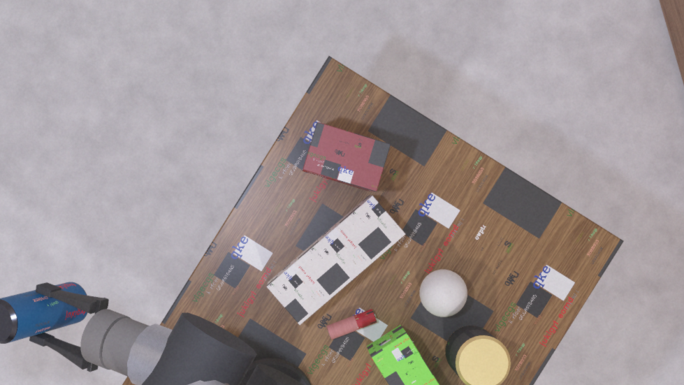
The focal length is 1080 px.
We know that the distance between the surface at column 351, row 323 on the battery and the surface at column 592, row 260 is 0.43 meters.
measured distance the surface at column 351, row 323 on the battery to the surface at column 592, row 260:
0.43 meters.
